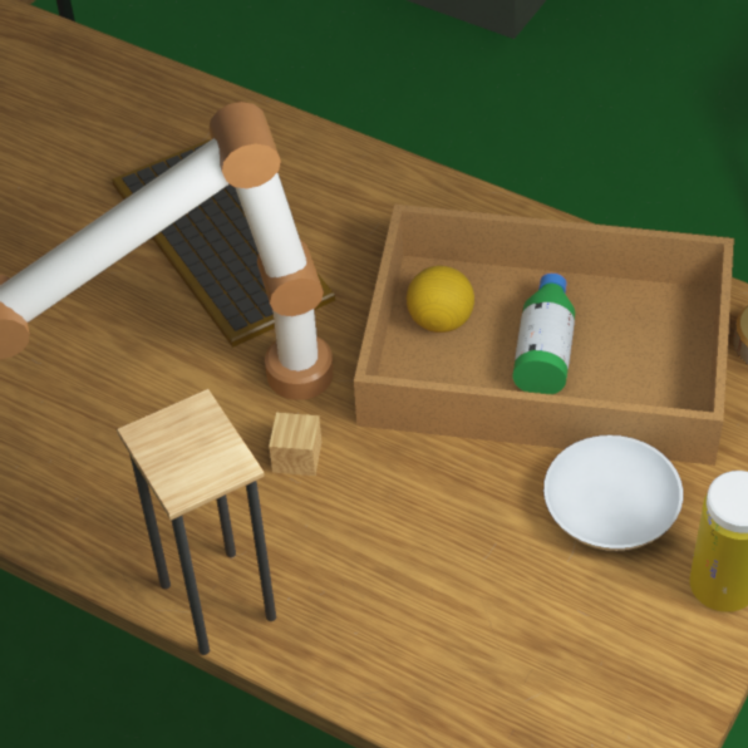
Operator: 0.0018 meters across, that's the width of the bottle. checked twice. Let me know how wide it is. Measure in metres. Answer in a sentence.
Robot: It looks closer to 0.06 meters, so I'd double-check that 0.0018 meters.
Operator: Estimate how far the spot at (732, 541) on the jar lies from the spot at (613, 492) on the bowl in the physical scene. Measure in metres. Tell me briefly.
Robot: Around 0.21 meters.
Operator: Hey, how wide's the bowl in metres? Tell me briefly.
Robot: Approximately 0.14 meters.
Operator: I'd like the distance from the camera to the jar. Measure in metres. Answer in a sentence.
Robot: I'd say 1.64 meters.
